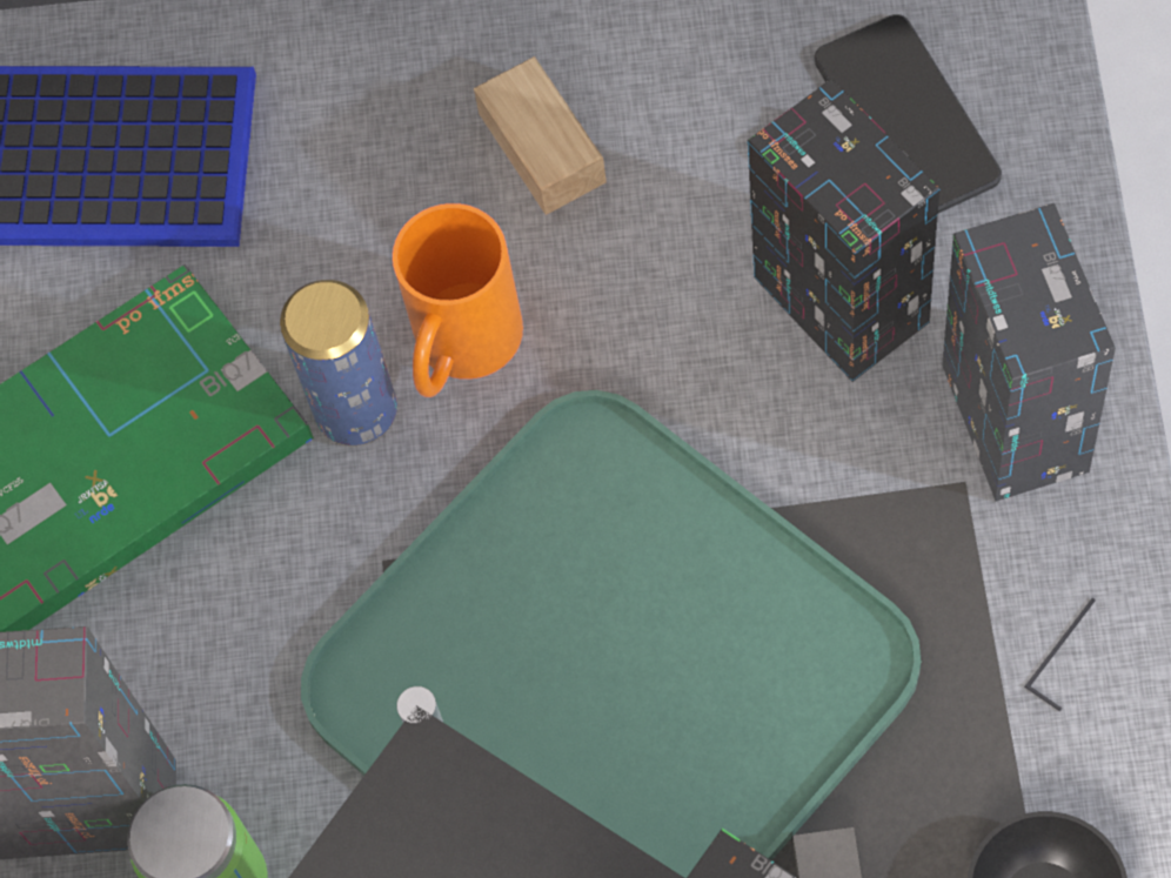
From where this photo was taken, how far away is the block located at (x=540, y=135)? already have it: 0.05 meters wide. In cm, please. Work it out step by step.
Real size ≈ 5.0 cm (as stated)
Edge pixels: (507, 157), (572, 113)
Apparent size = √((572 − 507)² + (157 − 113)²) = 78 px
Focal length ≈ 2920 px
Distance = focal length × real size / apparent size = 2920 × 5.0 / 78 = 187.2 cm
